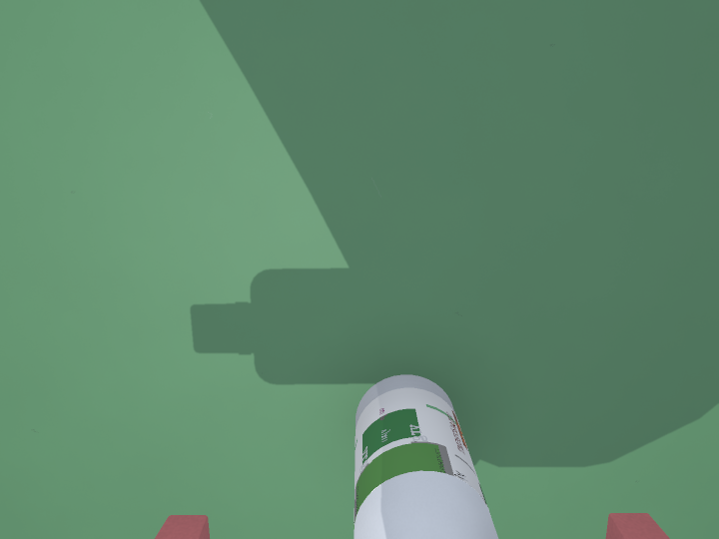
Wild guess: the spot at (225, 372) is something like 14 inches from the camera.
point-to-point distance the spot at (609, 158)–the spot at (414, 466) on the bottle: 6 inches
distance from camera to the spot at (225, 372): 11 inches
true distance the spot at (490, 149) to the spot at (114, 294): 8 inches
